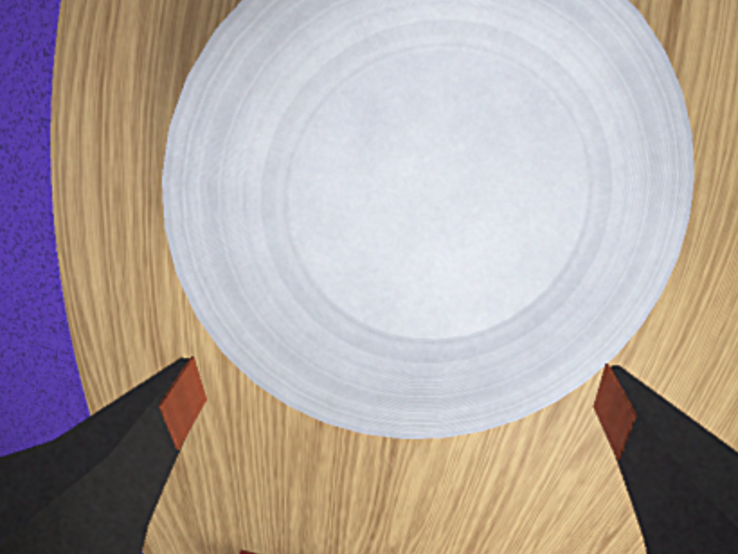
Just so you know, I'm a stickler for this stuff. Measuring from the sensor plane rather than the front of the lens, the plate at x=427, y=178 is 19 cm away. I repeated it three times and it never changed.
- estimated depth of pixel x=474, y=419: 23 cm
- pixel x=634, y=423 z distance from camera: 7 cm
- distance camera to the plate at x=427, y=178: 19 cm
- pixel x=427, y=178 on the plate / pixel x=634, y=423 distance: 14 cm
